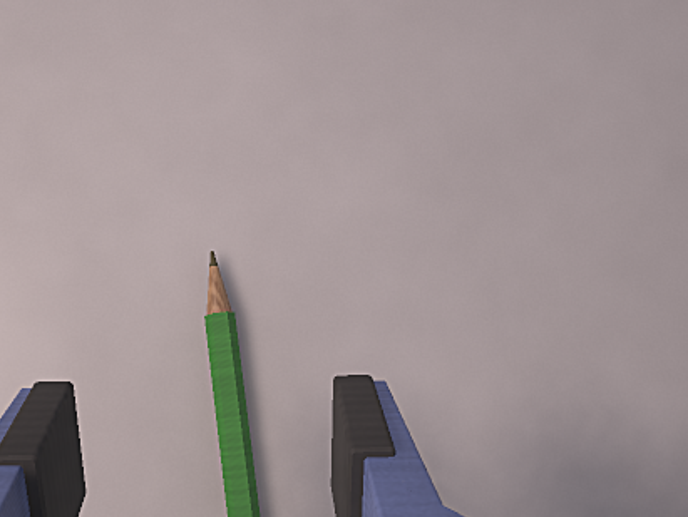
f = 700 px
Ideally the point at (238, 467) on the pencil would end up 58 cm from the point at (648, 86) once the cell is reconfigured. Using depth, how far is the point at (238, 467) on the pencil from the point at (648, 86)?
Around 19.7 cm
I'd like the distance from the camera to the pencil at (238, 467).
Around 20.7 cm
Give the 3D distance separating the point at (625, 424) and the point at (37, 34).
Around 23.7 cm
